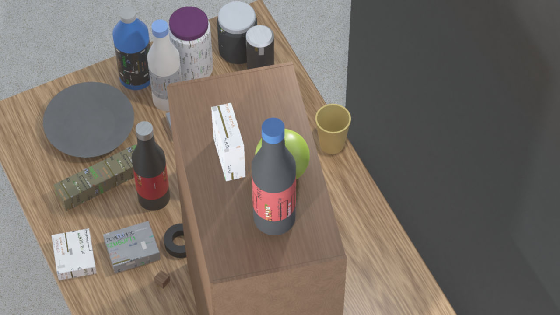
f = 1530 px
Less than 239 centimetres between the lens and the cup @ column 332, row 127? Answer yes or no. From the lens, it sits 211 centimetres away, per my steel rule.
yes
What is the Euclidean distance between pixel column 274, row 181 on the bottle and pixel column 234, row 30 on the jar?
approximately 67 centimetres
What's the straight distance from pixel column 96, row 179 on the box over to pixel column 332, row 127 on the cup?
approximately 33 centimetres
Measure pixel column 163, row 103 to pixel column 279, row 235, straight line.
approximately 60 centimetres
